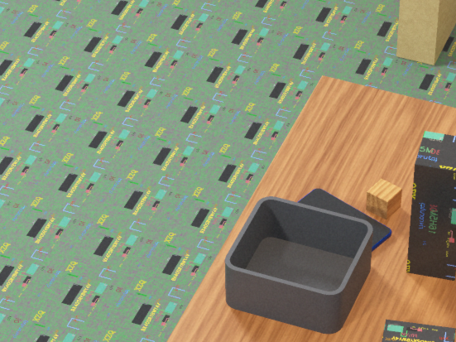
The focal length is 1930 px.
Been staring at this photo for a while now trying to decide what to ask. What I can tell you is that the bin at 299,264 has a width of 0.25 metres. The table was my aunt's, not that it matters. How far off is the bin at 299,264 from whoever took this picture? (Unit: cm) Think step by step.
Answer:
True span ≈ 25.0 cm, as given
Opposite edges: (232, 246), (364, 282)
Apparent span = √((364 - 232)² + (282 - 246)²) = 137 px
Depth = focal length × true span / apparent span = 1930 × 25.0 / 137 = 352.2 cm
